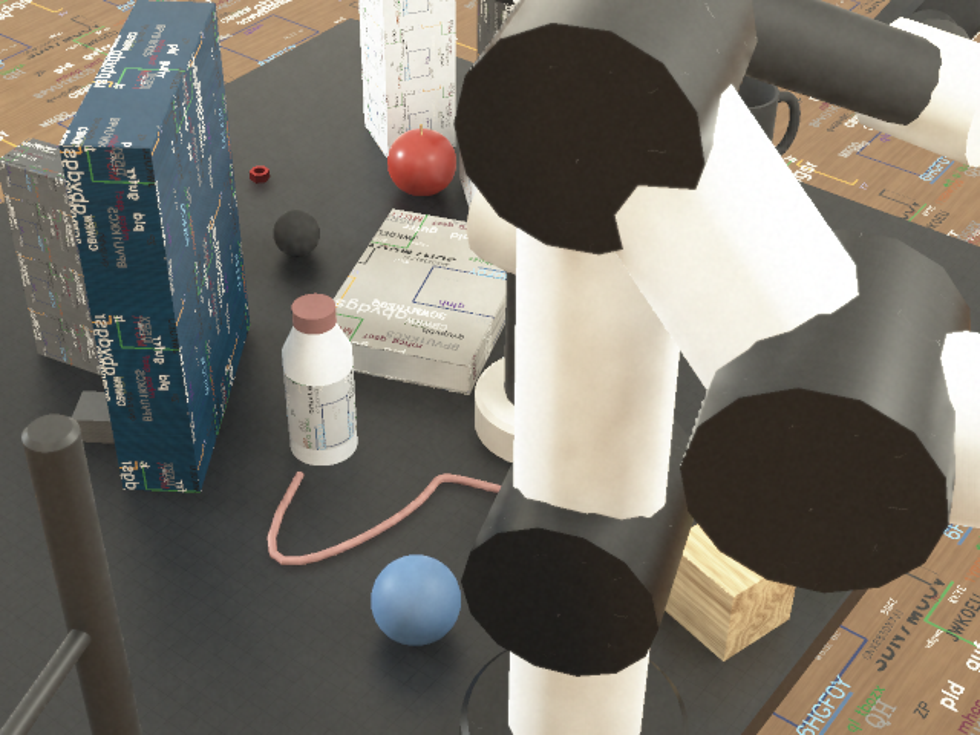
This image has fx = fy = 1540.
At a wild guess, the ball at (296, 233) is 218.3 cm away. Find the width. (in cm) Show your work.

Depth ≈ 129.8 cm
Endpoints: (273, 233), (319, 233)
Span in the image = 319 - 273 = 46 px
True span = depth · span in the image / focal length = 129.8 · 46 / 1540 = 3.9 cm
